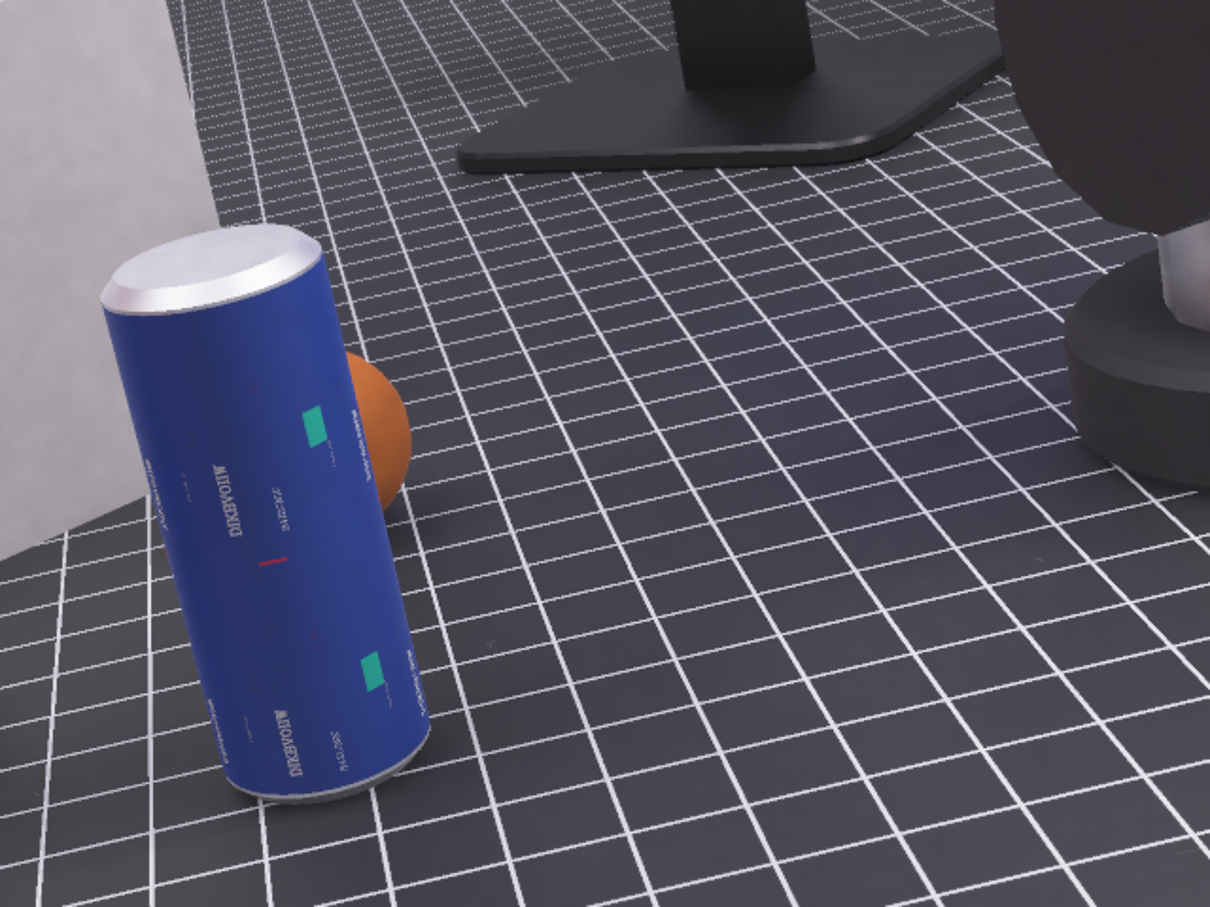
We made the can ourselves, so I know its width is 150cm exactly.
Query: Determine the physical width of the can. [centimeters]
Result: That 150cm doesn't fit this picture. I'd estimate 5.1cm.
